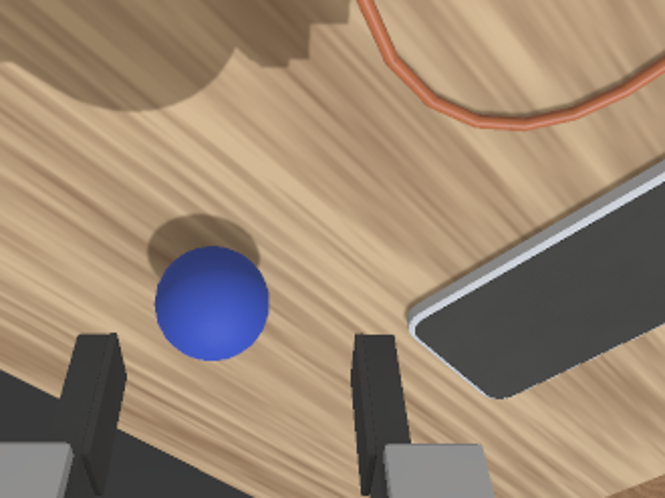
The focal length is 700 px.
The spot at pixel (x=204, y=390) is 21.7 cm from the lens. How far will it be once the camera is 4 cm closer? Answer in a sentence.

It works out to 17.7 cm.

